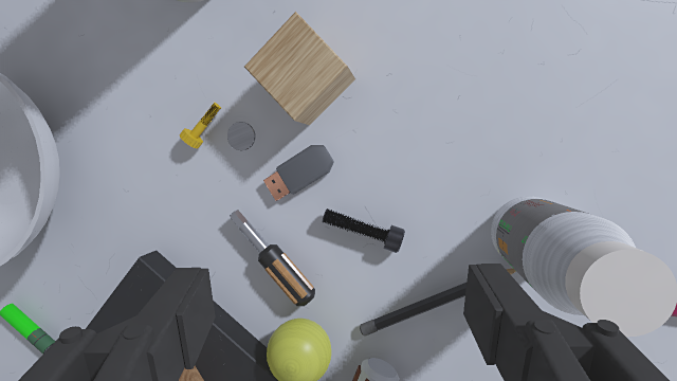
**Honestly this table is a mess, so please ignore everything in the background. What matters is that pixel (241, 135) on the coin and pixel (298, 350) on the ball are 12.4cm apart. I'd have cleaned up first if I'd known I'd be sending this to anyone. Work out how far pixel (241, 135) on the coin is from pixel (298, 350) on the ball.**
The direct distance between pixel (241, 135) on the coin and pixel (298, 350) on the ball works out to 12.4cm.

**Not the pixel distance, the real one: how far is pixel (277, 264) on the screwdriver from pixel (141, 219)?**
Pixel (277, 264) on the screwdriver and pixel (141, 219) are 9.6cm apart.

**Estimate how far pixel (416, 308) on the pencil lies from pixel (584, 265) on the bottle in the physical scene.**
The distance from pixel (584, 265) on the bottle to pixel (416, 308) on the pencil is 11.6cm.

